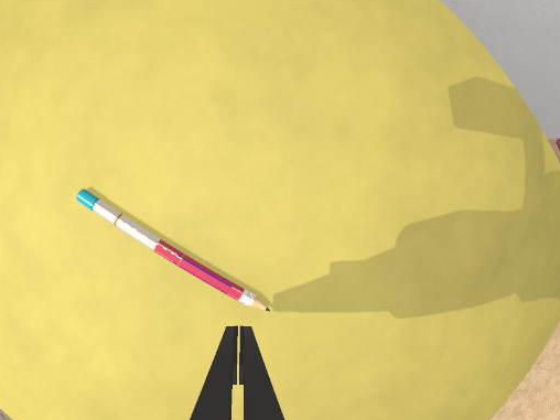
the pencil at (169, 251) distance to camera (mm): 166
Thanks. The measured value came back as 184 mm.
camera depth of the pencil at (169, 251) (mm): 184
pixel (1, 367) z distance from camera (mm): 175
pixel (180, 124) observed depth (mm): 187
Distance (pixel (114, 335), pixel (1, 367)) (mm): 152
